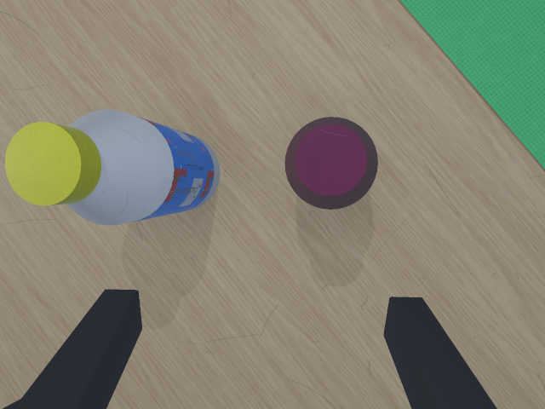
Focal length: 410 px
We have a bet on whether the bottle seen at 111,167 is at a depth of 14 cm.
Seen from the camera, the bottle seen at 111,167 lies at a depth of 17 cm.
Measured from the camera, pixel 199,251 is 29 cm away.
